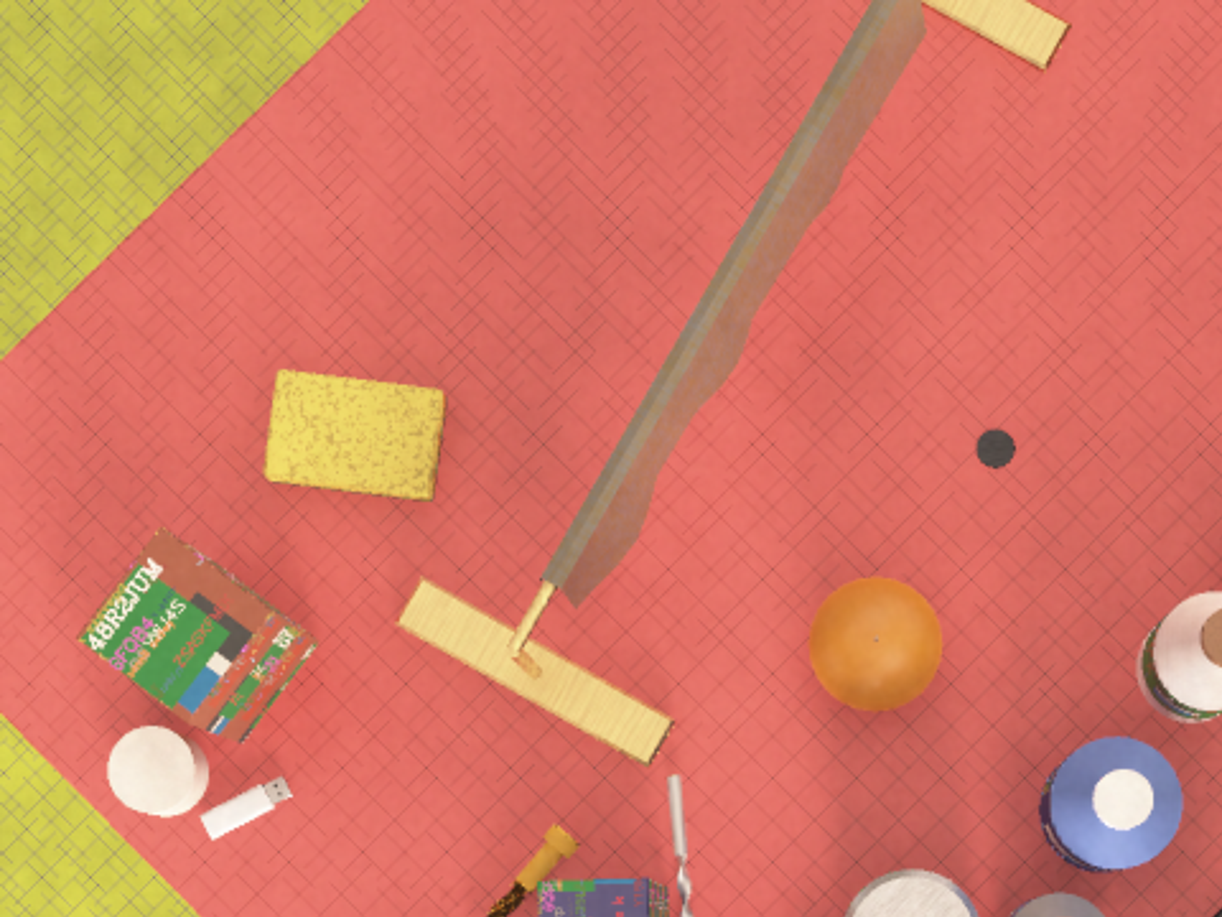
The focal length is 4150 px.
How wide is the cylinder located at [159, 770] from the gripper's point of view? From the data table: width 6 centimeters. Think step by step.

Physical size: about 6.0 cm (given)
So the width is 6.0 cm.
